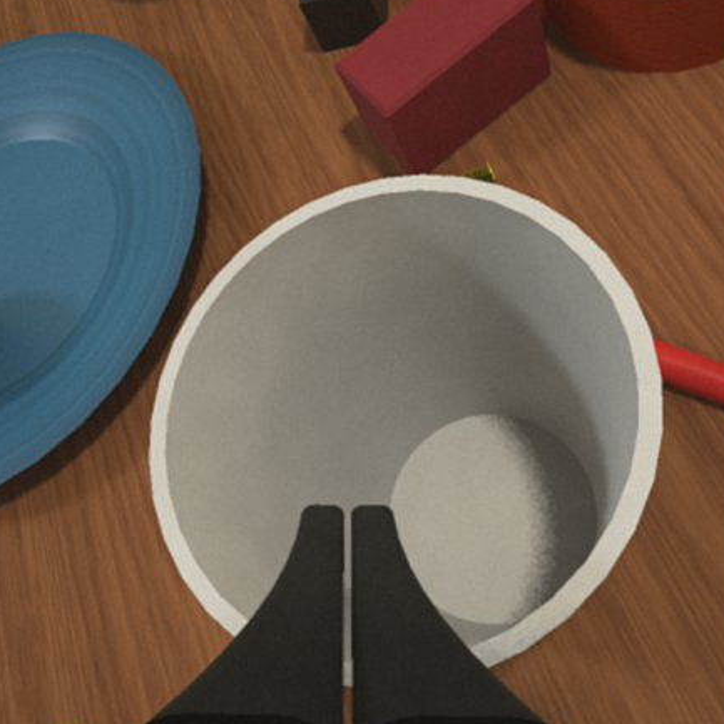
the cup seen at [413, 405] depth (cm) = 20
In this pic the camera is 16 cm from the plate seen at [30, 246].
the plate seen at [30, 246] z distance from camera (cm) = 16
